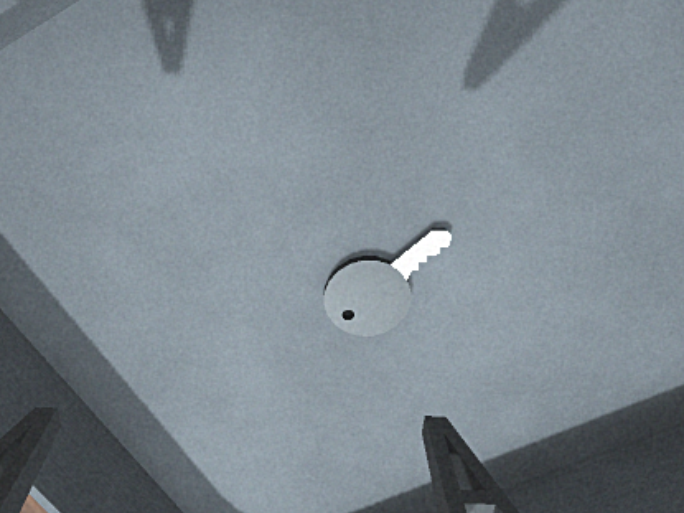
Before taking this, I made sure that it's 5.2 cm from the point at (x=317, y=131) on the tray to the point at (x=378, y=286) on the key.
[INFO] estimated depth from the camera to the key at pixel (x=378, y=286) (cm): 18.5
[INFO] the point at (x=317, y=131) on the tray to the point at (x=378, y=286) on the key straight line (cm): 5.2
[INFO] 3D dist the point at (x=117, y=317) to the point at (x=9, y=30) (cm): 9.1
